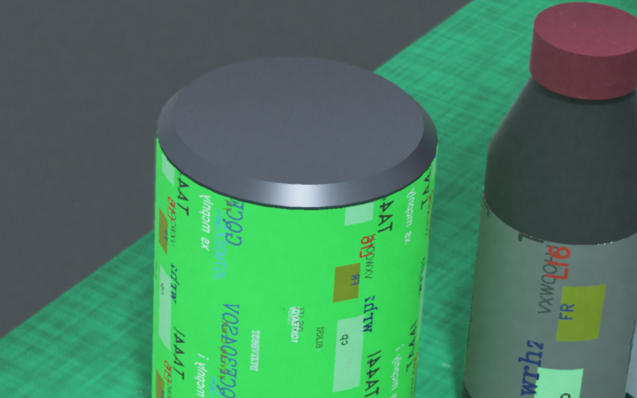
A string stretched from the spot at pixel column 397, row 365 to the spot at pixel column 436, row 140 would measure 63 mm.
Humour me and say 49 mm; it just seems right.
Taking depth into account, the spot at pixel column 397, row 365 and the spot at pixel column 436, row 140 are 63 mm apart.
